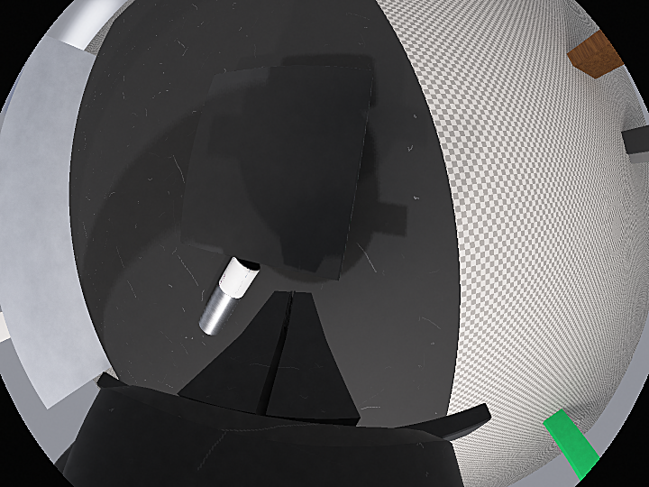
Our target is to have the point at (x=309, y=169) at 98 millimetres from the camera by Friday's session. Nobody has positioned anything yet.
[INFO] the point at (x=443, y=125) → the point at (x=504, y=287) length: 698 millimetres
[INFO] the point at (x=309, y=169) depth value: 94 millimetres
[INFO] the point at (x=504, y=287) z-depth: 683 millimetres
